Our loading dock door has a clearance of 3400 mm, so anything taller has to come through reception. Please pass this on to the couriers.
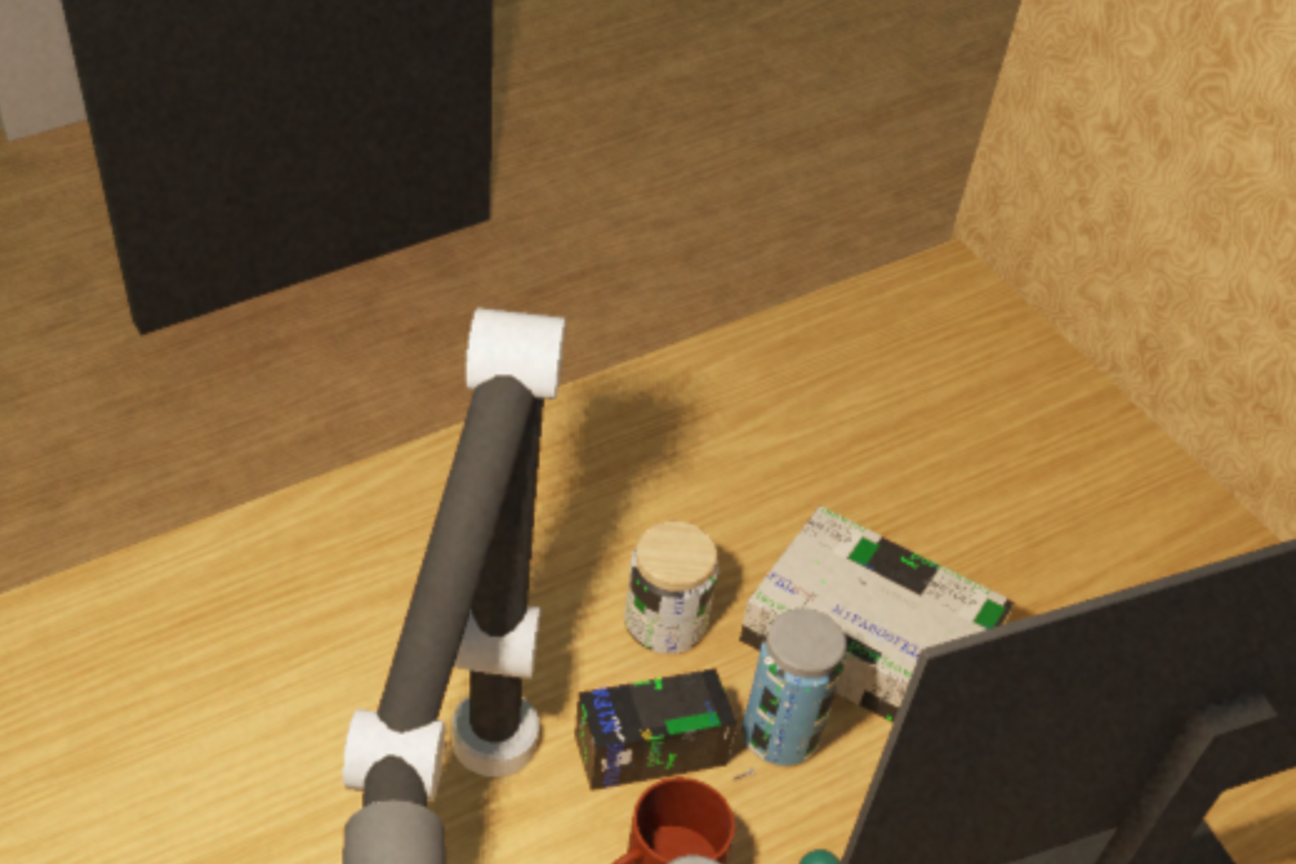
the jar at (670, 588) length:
124 mm.
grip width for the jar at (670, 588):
75 mm.
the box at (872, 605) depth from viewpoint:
1492 mm.
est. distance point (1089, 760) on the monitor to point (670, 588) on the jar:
411 mm.
